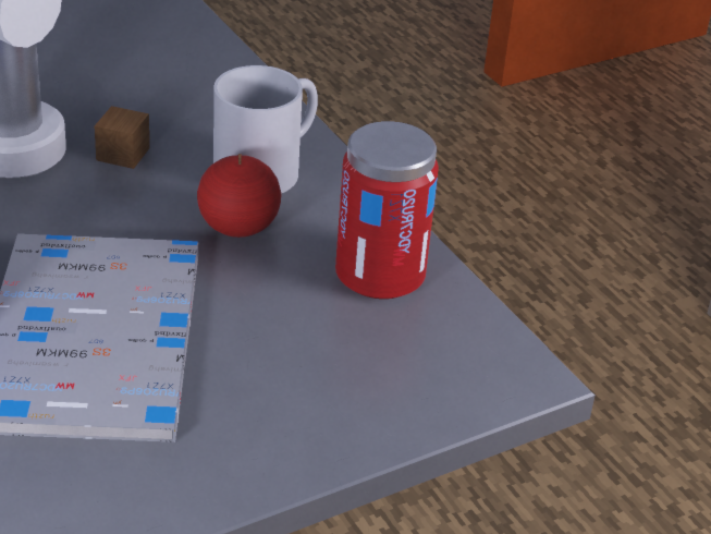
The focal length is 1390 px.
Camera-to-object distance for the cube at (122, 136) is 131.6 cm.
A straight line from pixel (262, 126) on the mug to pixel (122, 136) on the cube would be 14.8 cm long.
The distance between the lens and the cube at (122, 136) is 131.6 cm.
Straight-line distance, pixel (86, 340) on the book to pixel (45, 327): 3.8 cm.
